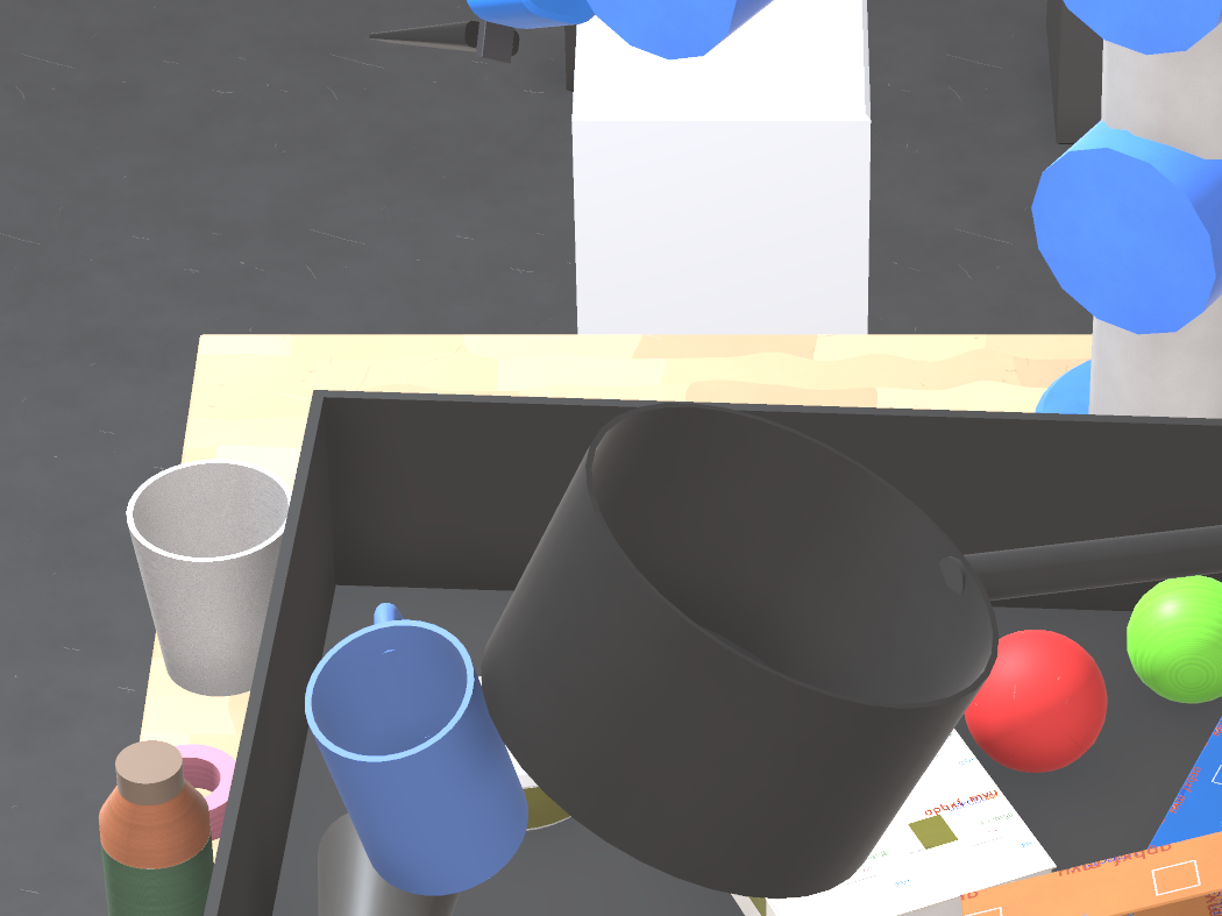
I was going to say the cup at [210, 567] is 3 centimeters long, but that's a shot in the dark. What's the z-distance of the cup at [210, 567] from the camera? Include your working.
Physical span ≈ 10.9 cm
Opposite edges: (172, 679), (218, 460)
Span in pixels = sqrt((218 - 172)^2 + (679 - 460)^2) = 224 px
Focal length ≈ 5090 px
Depth = focal length * physical span / span in pixels = 5090 * 10.9 / 224 = 247.7 cm
